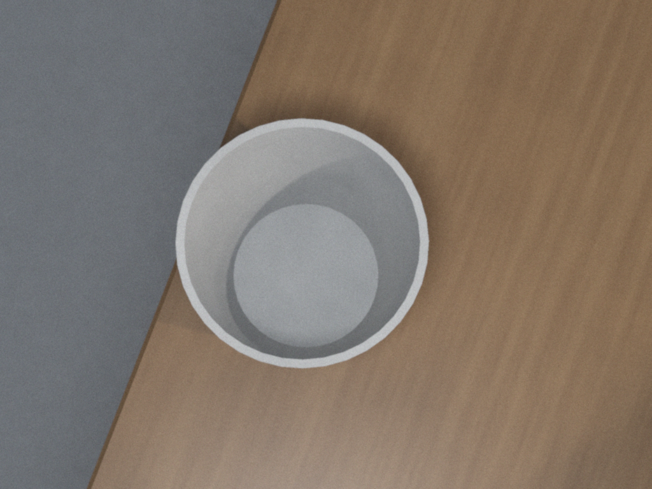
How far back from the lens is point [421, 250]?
724 mm
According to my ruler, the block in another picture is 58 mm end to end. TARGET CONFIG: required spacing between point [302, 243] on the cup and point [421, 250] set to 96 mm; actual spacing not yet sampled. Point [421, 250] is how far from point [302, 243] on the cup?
90 mm
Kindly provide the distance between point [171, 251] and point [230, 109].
126 mm
